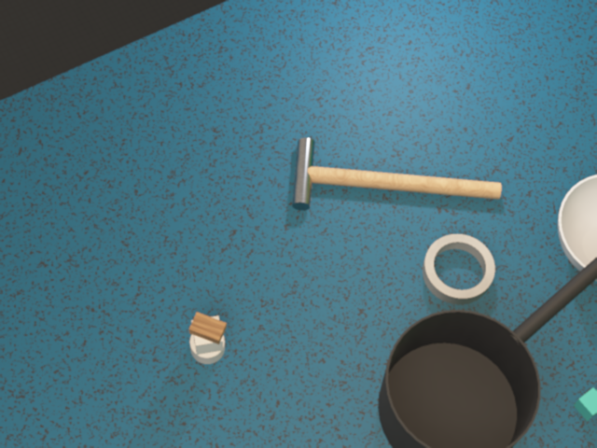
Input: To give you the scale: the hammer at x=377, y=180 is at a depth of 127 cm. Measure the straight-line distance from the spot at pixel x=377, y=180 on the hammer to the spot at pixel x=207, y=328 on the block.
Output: about 28 cm
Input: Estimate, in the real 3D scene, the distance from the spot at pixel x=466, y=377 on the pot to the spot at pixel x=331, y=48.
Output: about 45 cm
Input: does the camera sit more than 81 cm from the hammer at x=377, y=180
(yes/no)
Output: yes
